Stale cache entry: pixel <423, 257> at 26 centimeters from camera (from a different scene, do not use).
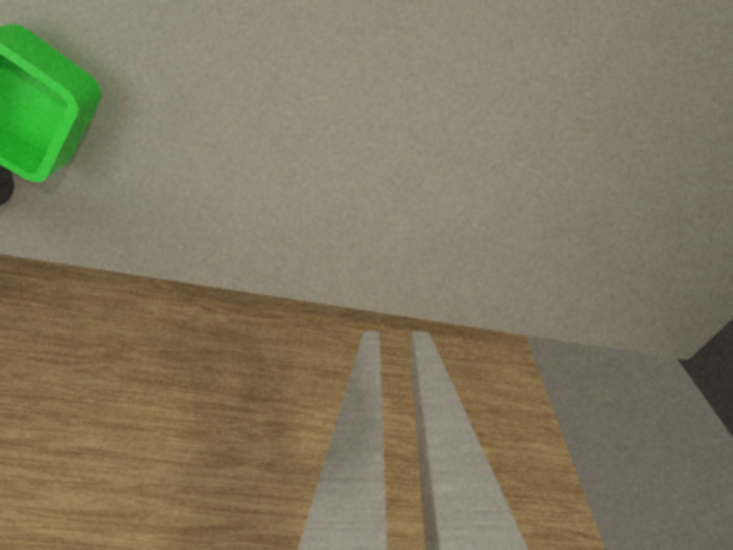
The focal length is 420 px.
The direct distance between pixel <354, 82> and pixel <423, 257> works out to 19.2 centimeters.
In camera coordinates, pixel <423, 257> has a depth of 45.5 centimeters.
